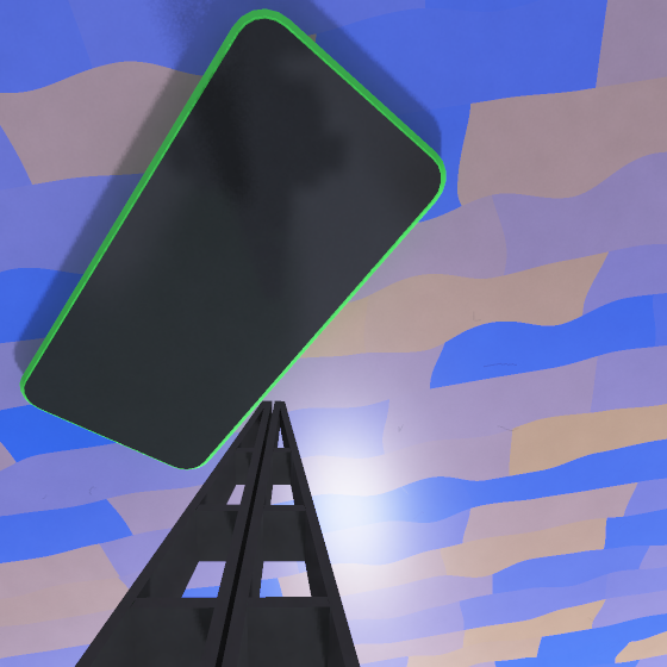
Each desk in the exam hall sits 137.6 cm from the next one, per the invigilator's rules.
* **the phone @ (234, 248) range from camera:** 15.2 cm
